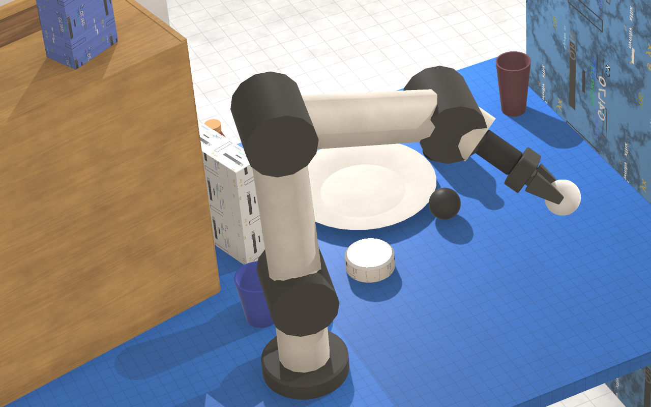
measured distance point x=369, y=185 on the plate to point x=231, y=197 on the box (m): 0.33
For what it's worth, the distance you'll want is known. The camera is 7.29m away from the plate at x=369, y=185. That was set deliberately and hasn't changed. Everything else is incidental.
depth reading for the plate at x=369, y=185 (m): 7.29
